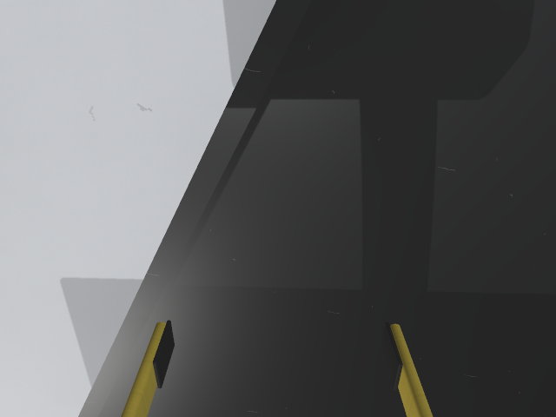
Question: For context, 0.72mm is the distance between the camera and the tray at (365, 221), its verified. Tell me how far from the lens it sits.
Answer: It looks closer to 111mm, so I'd double-check that 0.72mm.

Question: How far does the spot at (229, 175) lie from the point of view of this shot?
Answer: 107mm

